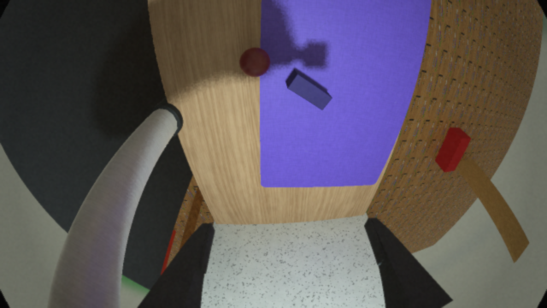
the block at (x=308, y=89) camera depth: 33.3 cm.
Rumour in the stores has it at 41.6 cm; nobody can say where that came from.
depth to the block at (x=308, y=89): 33.3 cm.
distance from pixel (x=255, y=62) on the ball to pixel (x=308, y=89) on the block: 10.9 cm.
